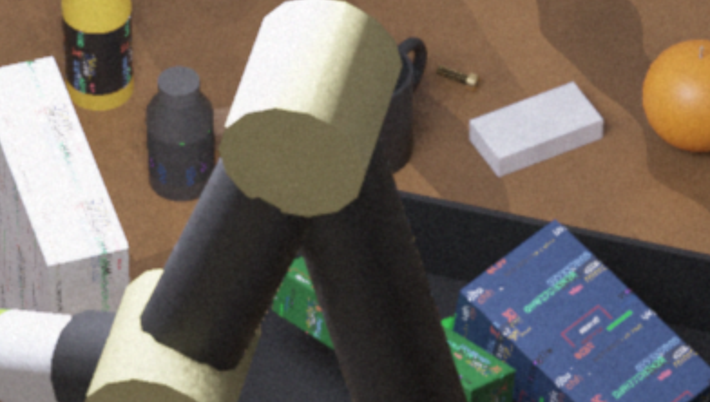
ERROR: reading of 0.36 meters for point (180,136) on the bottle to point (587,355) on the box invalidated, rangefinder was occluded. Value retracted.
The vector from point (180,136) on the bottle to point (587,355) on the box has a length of 0.38 meters.
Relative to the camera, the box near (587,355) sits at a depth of 4.81 meters.
